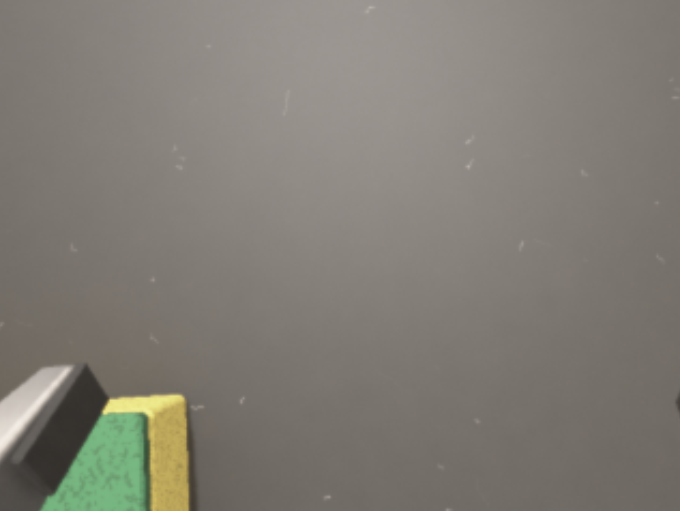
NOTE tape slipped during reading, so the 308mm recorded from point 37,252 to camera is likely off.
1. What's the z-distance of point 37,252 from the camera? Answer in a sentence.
The camera sees point 37,252 at a depth of 242mm.
